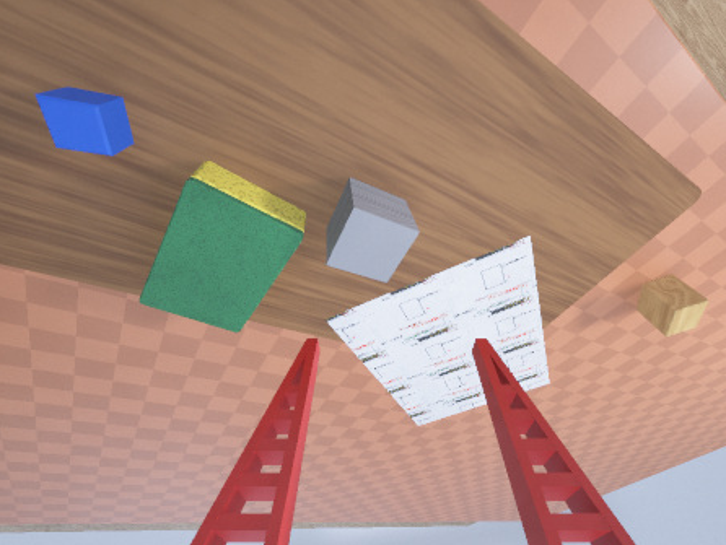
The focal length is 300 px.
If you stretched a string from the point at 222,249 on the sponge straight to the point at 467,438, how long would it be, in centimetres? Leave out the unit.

54.4

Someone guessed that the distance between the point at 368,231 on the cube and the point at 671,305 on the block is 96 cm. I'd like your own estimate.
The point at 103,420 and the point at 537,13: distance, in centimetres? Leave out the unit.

57.7

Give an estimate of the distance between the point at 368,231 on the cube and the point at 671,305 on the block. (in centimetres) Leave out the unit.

33.4

